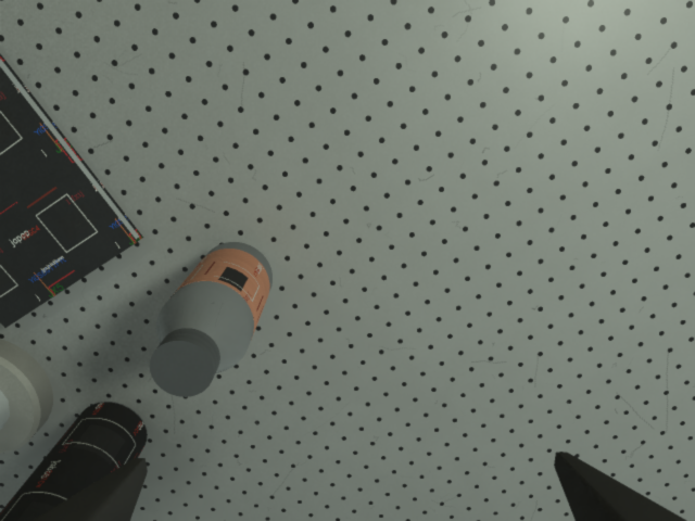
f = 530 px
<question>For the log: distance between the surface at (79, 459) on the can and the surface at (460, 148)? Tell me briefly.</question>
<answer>The distance is about 312 millimeters.</answer>
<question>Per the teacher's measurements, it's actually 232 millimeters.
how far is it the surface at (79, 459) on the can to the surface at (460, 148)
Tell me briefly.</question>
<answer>I get 232 millimeters.</answer>
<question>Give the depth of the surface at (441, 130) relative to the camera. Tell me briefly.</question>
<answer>It's 246 millimeters away.</answer>
